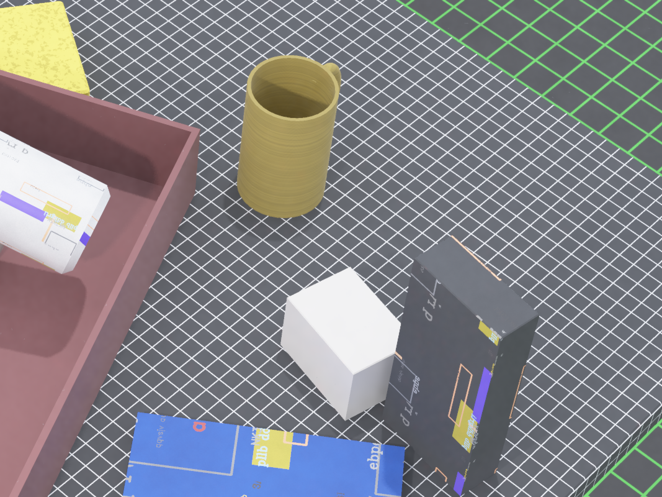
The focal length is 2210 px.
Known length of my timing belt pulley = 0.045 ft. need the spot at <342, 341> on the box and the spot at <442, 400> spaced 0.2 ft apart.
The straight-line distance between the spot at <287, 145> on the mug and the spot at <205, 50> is 0.7 ft.
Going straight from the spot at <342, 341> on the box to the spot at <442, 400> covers 0.3 ft.
